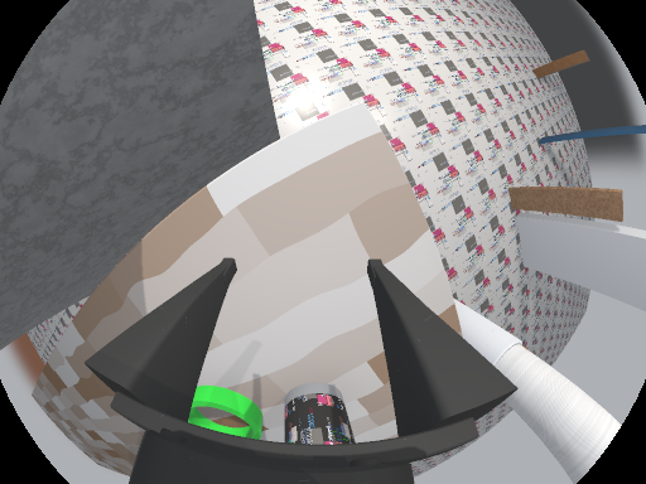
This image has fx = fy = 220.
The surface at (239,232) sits 15.5 centimeters from the camera.
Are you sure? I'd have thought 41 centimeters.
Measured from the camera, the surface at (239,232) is 15.5 centimeters away.
